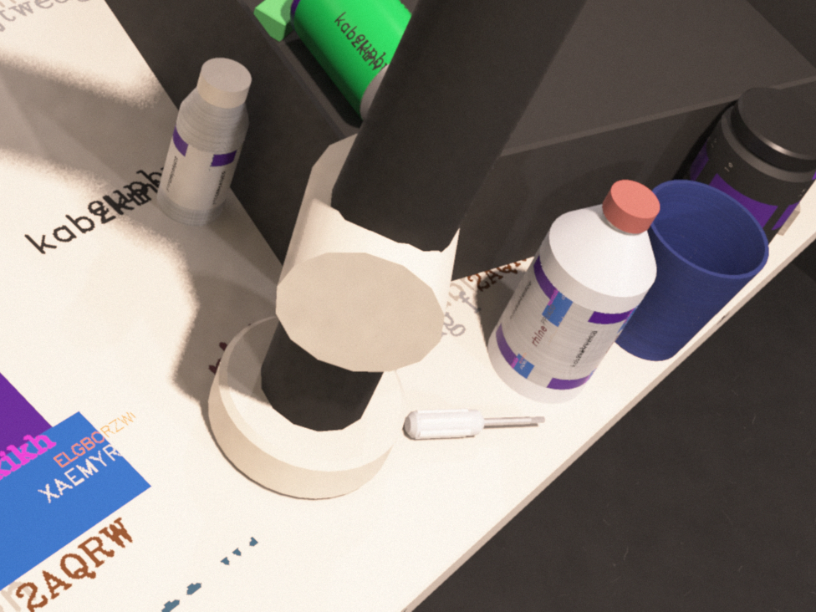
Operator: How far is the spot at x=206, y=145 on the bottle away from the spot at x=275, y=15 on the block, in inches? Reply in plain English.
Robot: That's roughly 8.7 inches.
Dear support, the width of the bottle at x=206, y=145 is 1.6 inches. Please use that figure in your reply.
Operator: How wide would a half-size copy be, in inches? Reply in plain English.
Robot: It works out to 0.8 inches.
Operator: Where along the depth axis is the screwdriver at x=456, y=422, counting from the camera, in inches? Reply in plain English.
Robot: The depth is 31.4 inches.
